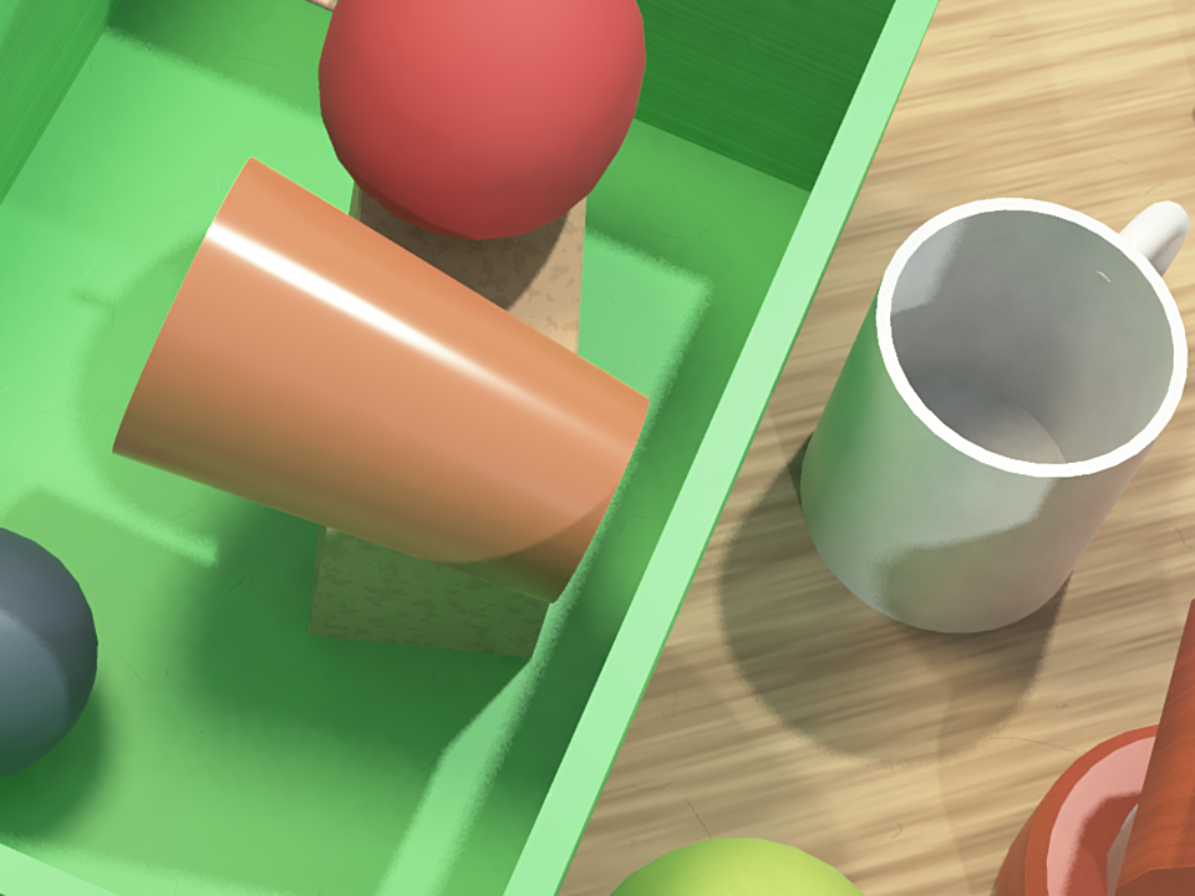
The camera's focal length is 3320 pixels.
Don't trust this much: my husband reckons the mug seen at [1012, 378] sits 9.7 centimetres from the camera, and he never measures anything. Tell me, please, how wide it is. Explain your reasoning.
Depth: about 73.9 cm
Endpoints: (858, 332), (1143, 459)
Size in pixels = sqrt((1143 - 858)^2 + (459 - 332)^2) = 312 px
Actual size = depth * size in pixels / focal length = 73.9 * 312 / 3320 = 6.9 cm
